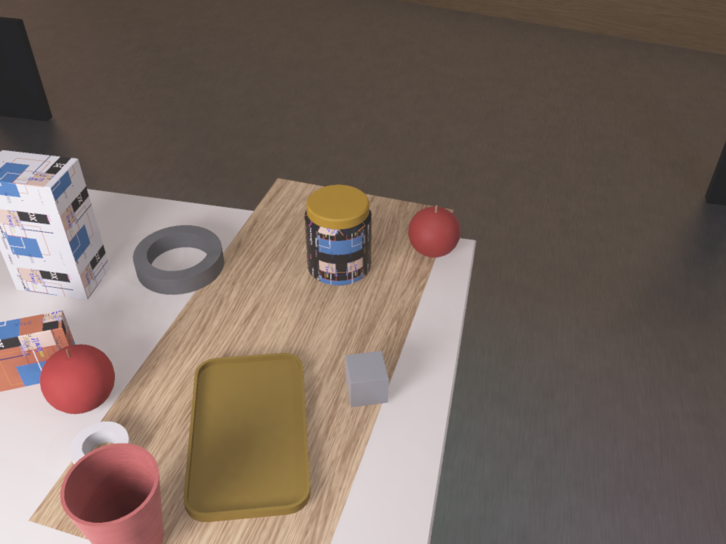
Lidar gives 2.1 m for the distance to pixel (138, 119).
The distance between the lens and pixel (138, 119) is 2.1 m.
